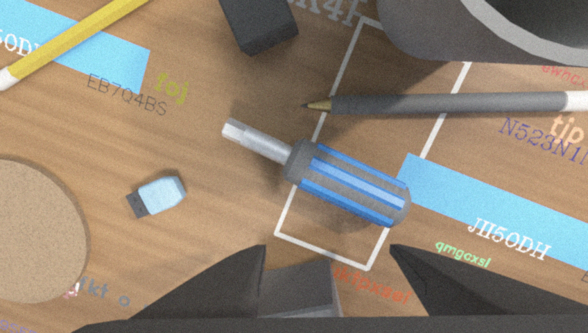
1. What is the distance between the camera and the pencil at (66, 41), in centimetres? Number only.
15.3
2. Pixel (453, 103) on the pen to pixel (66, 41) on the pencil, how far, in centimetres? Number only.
18.4
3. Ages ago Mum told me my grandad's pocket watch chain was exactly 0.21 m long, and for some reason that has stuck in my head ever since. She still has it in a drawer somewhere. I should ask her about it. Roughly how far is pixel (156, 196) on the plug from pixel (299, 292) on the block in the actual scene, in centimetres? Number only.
8.8
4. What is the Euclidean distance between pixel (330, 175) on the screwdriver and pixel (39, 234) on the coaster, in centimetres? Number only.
16.8
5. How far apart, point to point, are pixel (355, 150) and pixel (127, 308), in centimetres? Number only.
16.3
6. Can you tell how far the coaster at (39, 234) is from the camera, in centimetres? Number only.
18
